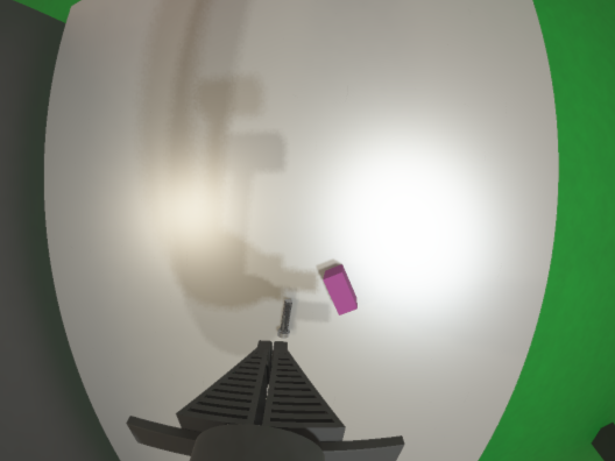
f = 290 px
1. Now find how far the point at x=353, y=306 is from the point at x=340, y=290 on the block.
approx. 1.9 cm
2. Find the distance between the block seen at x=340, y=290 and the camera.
approx. 23.7 cm
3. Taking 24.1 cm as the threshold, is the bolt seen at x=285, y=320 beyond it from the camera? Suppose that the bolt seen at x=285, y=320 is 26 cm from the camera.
yes
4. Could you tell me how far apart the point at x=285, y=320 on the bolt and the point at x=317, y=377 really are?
approx. 7.9 cm
